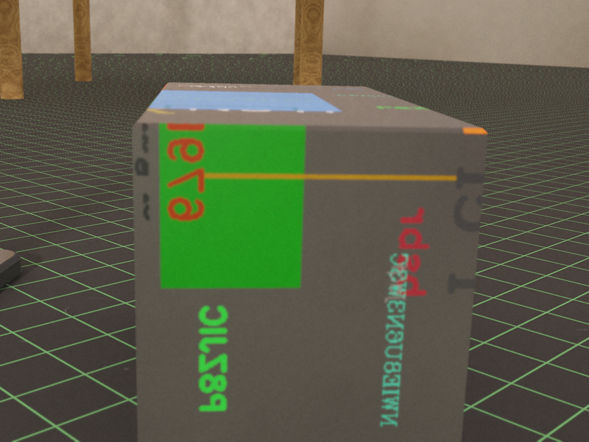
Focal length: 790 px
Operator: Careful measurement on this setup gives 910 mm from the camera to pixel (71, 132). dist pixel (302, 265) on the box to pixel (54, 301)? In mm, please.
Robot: about 192 mm
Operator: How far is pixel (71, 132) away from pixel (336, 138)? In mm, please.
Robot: about 779 mm
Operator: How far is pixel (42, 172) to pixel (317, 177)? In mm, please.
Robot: about 518 mm
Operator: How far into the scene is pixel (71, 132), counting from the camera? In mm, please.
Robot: 910 mm
